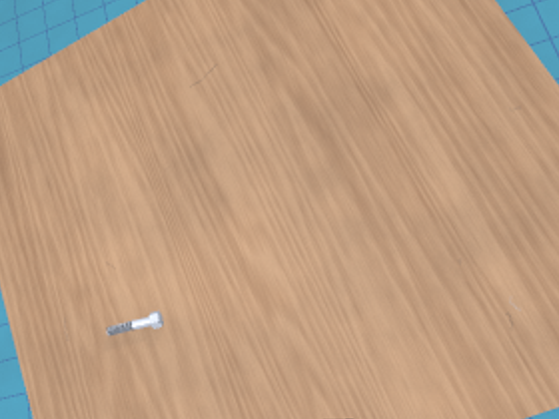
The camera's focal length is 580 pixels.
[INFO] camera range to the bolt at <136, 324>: 0.282 m
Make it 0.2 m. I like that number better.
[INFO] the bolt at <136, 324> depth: 0.282 m
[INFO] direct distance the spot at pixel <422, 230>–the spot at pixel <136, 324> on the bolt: 0.142 m
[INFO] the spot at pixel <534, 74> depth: 0.307 m
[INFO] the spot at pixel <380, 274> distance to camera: 0.282 m
